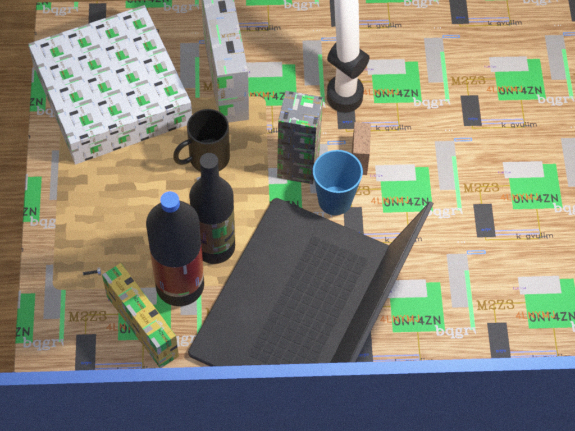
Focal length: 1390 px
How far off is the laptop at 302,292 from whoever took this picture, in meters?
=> Roughly 2.48 m
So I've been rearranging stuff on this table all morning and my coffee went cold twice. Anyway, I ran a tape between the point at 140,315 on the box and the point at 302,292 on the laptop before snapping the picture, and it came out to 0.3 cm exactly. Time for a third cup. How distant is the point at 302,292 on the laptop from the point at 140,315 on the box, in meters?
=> Roughly 0.3 m. The 0.3 cm figure must have the wrong number or unit.
